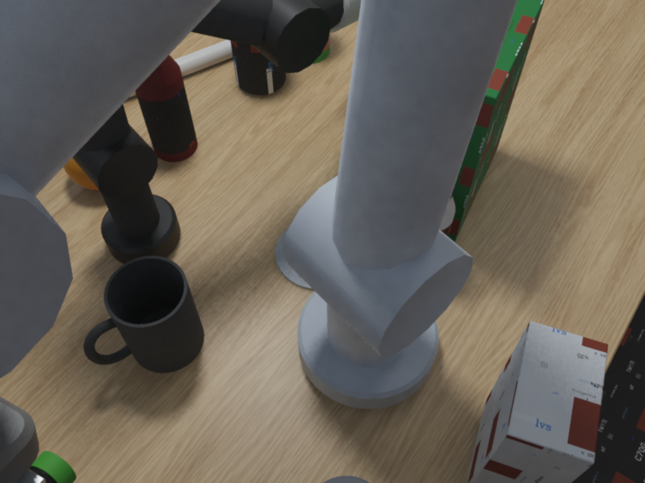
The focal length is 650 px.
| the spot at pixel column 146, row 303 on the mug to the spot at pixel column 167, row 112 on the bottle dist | 22.9 cm |
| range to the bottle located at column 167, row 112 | 75.8 cm |
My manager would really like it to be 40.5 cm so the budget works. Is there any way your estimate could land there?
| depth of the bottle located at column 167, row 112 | 75.8 cm |
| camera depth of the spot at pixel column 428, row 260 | 48.5 cm |
